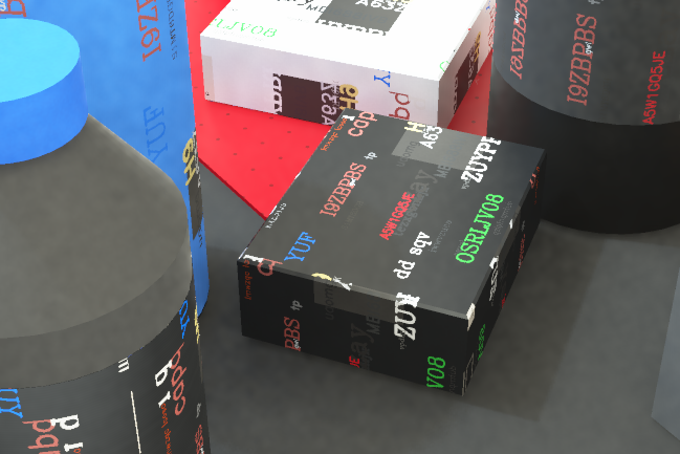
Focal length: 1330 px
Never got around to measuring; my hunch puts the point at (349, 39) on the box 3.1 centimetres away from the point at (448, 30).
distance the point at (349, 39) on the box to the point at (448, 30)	3.4 centimetres.
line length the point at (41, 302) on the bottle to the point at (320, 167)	15.4 centimetres.
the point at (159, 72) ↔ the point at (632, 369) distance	15.1 centimetres.
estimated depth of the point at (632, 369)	36.2 centimetres.
